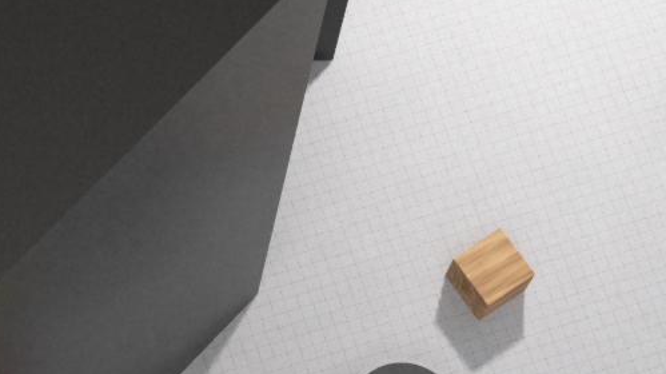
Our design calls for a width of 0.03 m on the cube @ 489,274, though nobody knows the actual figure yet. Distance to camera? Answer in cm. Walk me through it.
Physical size ≈ 4.8 cm
Edge pixels: (461, 295), (518, 252)
Size in the image = √((518 − 461)² + (295 − 252)²) = 71 px
Focal length ≈ 2290 px
Depth = focal length × physical size ÷ size in the image = 2290 × 4.8 ÷ 71 = 154.8 cm
